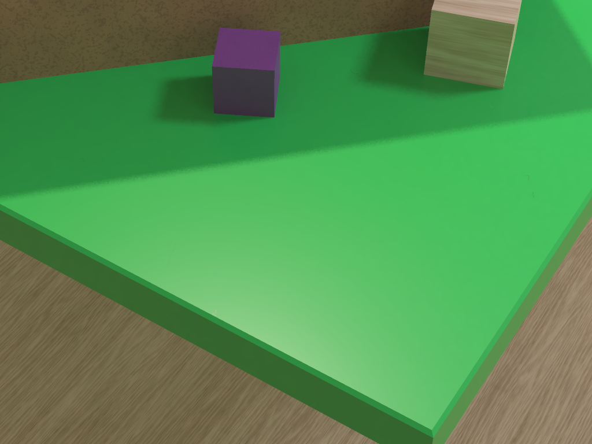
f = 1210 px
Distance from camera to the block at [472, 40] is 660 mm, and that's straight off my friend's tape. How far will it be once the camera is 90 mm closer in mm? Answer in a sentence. That comes to 570 mm.
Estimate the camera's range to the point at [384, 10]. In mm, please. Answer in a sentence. It's 700 mm away.
